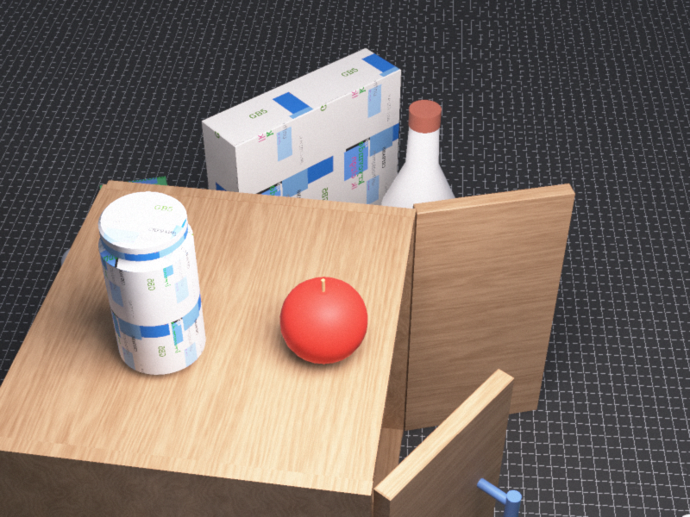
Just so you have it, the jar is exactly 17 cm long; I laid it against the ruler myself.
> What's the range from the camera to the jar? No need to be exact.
It's 92 cm away.
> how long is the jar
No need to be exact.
17 cm end to end.
